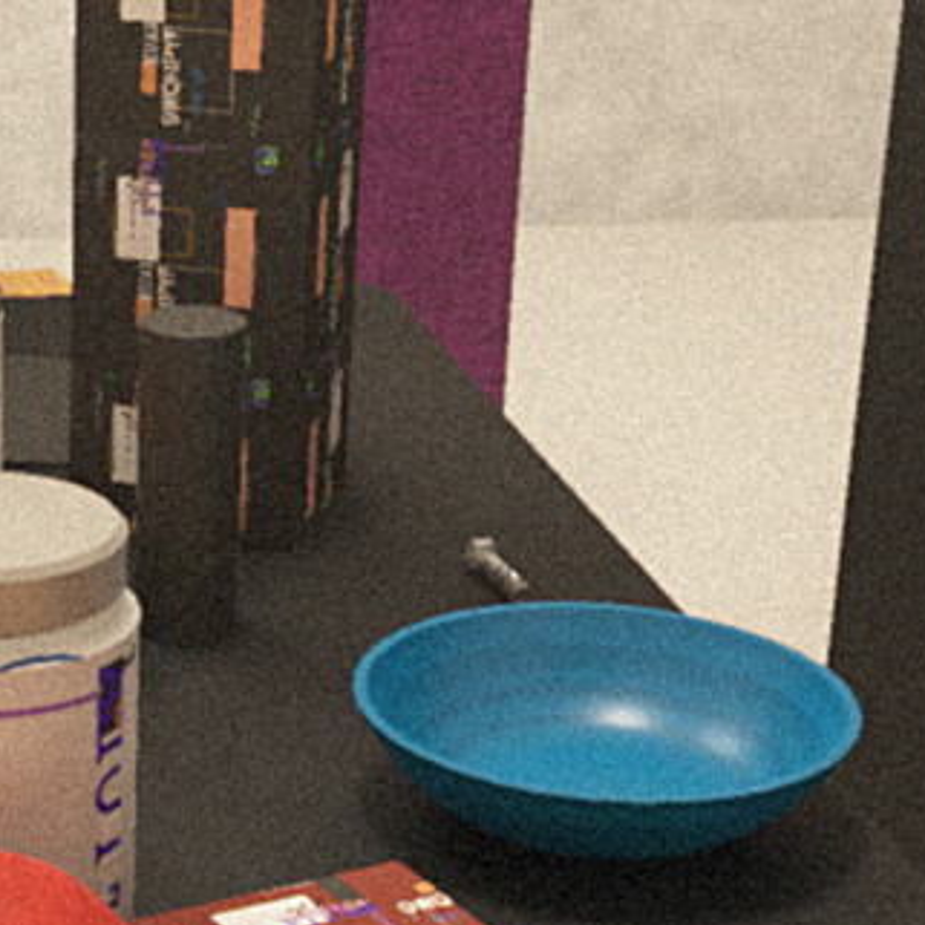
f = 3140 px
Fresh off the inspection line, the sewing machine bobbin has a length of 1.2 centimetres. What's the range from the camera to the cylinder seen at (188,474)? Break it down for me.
Real span ≈ 9.0 cm
Endpoints: (186, 644), (193, 307)
Span in pixels = √((193 − 186)² + (644 − 307)²) = 337 px
Distance = focal length × real span ÷ span in pixels = 3140 × 9.0 ÷ 337 = 83.9 cm
